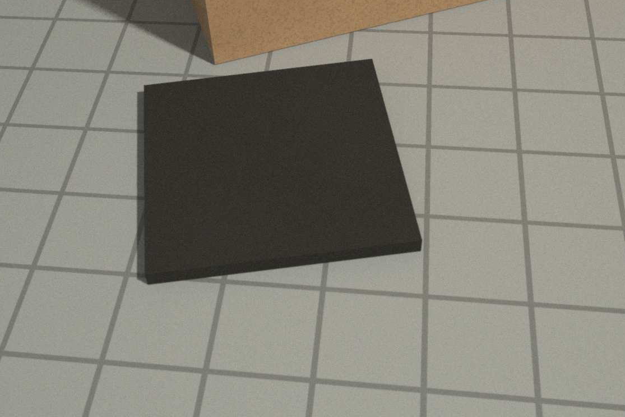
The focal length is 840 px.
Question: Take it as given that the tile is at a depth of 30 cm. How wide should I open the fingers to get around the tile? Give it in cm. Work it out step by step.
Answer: Distance ~ 30.0 cm (from the question)
Edges: (144, 185), (398, 153)
Span in the image = sqrt((398 - 144)**2 + (185 - 153)**2) = 256 px
True span = distance * span in the image / focal length = 30.0 * 256 / 840 = 9.1 cm
